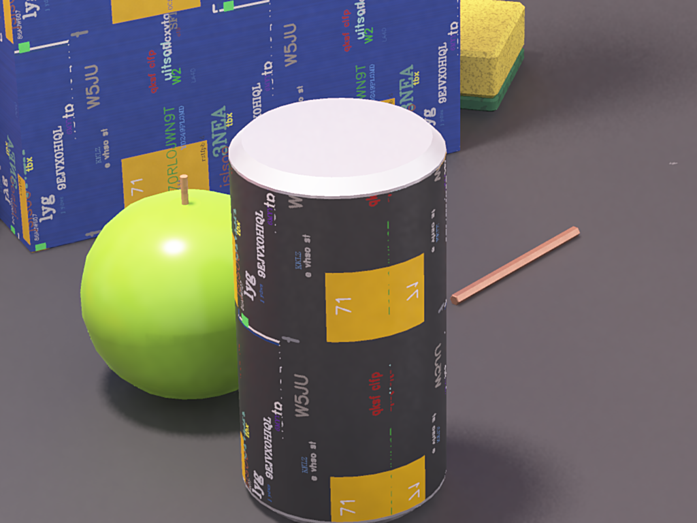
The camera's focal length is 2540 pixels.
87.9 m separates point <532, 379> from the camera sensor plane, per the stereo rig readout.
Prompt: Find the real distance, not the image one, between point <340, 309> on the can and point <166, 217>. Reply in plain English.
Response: That's roughly 10.8 centimetres.

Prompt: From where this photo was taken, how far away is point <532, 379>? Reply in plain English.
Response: Roughly 87.9 centimetres. The 87.9 m figure must have the wrong number or unit.

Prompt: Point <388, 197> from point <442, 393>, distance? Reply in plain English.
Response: Just about 8.2 centimetres.

